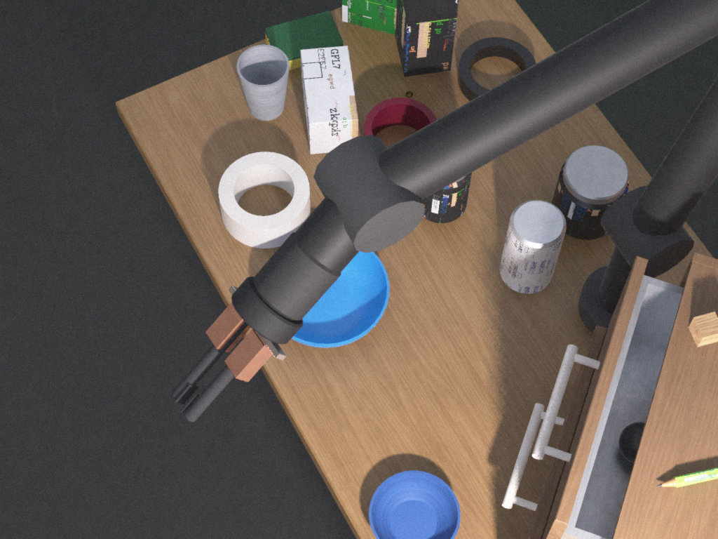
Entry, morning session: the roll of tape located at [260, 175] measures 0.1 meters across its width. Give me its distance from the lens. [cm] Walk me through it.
Physical size ≈ 10.0 cm (given)
Edges: (219, 202), (309, 198)
Size in the image = sqrt((309 - 219)^2 + (202 - 198)^2) = 90 px
Focal length ≈ 1320 px
Distance = focal length * physical size / size in the image = 1320 * 10.0 / 90 = 146.7 cm
